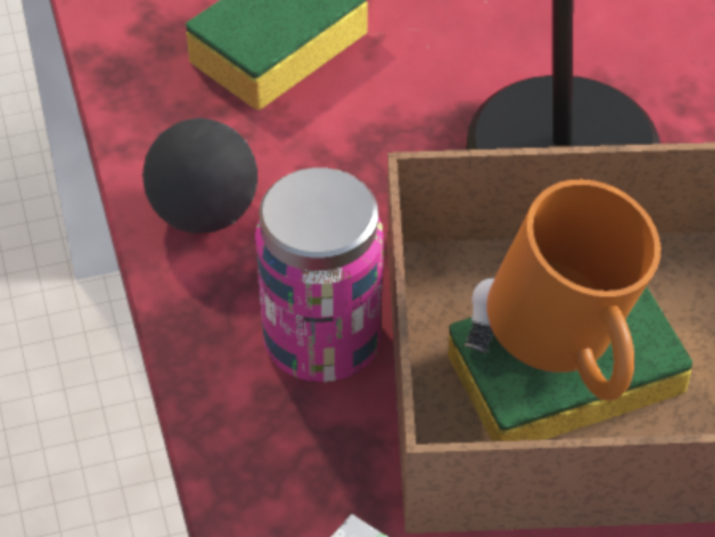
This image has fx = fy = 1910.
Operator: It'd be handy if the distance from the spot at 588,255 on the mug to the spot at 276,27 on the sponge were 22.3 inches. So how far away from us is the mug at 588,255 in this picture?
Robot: That's 40 inches.
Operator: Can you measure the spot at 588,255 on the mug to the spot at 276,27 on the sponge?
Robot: Roughly 11 inches.
